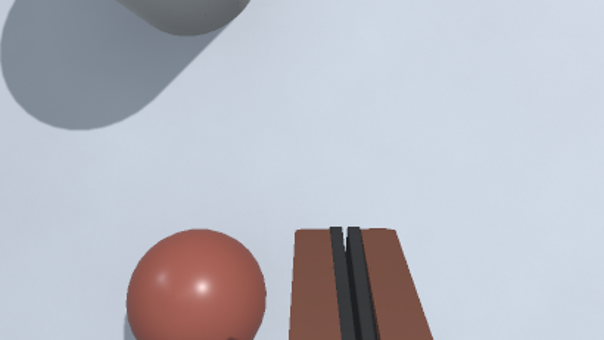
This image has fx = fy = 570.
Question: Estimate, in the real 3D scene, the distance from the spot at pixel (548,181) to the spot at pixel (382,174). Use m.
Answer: 0.055 m.

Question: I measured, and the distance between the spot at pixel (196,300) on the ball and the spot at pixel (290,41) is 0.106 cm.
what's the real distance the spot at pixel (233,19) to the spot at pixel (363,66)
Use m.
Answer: 0.055 m.

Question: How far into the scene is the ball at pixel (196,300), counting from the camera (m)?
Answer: 0.16 m.

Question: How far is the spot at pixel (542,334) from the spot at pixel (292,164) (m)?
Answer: 0.099 m.

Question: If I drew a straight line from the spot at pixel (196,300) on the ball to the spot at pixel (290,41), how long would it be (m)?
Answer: That 0.106 cm doesn't fit this picture. I'd estimate 0.106 m.

